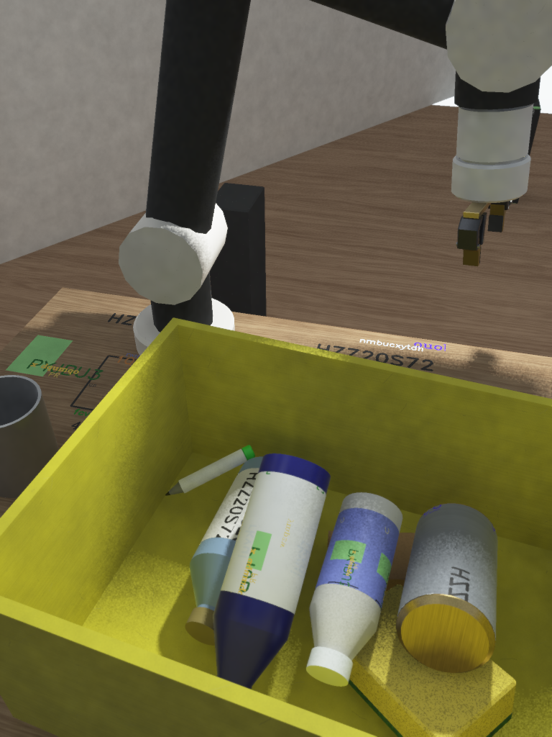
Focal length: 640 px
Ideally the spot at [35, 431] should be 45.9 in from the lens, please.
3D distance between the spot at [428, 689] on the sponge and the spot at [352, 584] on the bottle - 3.3 in.
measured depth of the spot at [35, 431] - 24.4 in.
